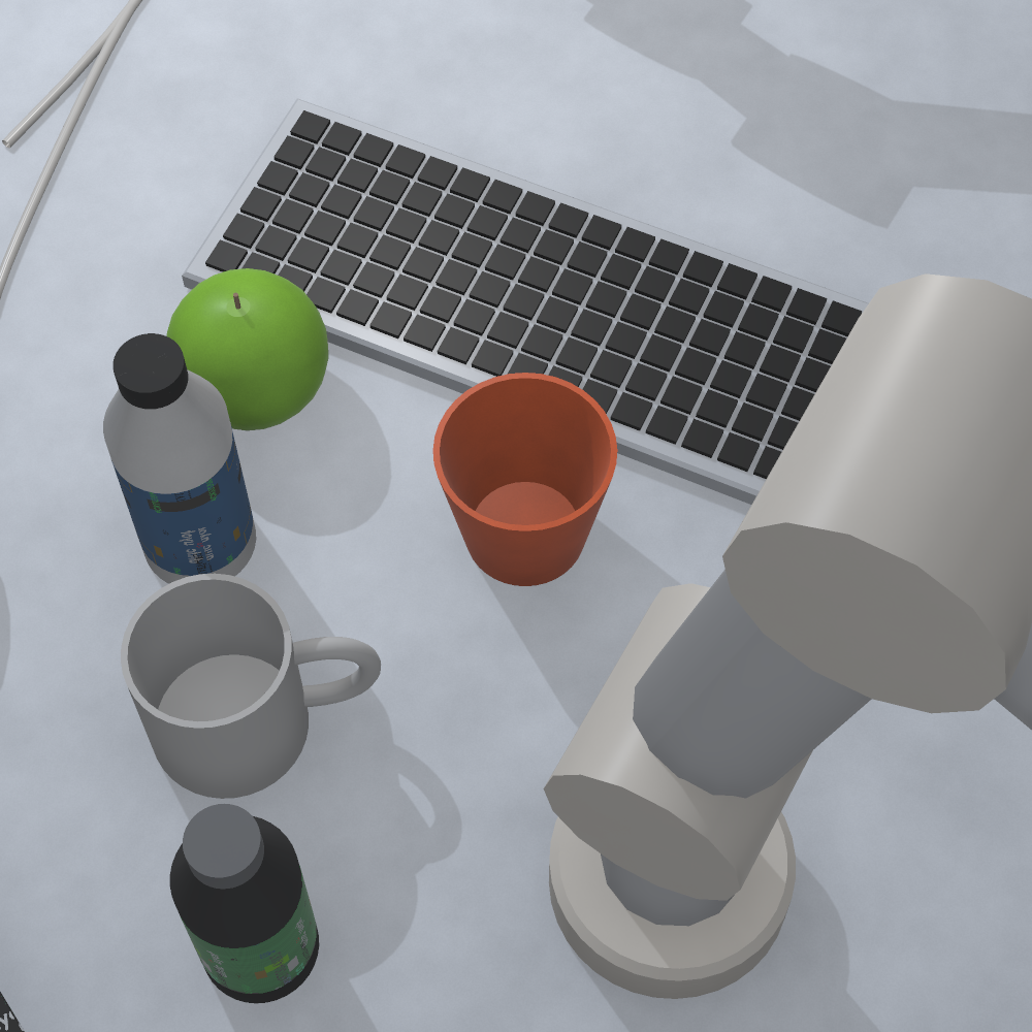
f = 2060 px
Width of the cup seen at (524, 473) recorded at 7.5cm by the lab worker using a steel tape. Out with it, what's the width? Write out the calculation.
Physical span ≈ 7.5 cm (as stated)
There's nothing to calculate: the width is 7.5 cm.
